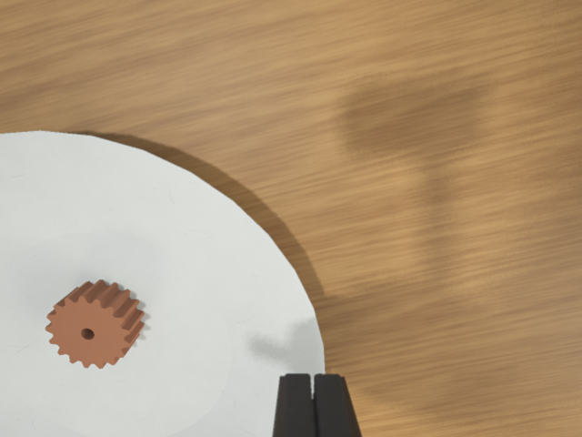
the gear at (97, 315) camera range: 164mm
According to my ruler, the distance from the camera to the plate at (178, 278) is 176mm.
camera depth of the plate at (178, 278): 176mm
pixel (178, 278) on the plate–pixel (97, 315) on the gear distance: 39mm
